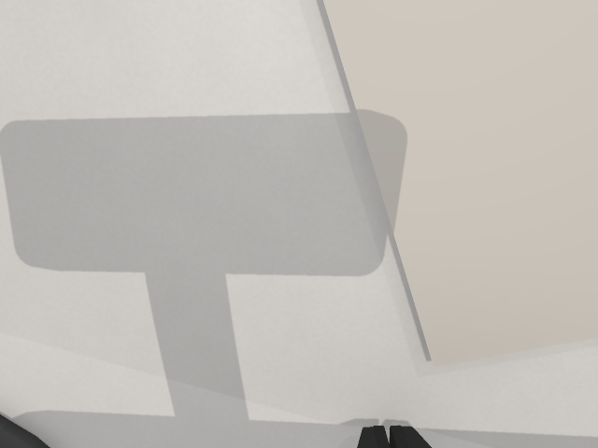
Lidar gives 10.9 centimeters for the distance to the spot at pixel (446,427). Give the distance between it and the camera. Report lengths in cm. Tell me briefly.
Depth: 10.9 centimeters.

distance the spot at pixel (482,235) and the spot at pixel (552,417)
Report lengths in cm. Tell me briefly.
4.3 centimeters

